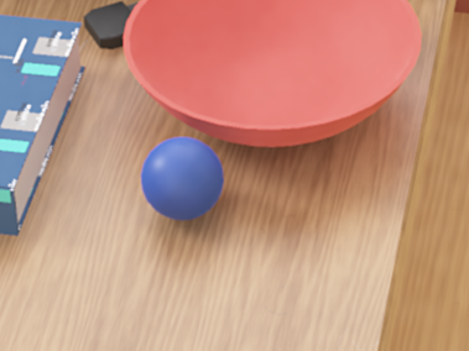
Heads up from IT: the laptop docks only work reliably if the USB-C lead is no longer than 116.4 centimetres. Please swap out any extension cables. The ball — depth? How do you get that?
True size ≈ 3.9 cm
Endpoints: (141, 178), (223, 178)
Apparent size = 223 - 141 = 82 px
Focal length ≈ 2400 px
Distance from the camera = focal length * true size / apparent size = 2400 * 3.9 / 82 = 114.1 cm
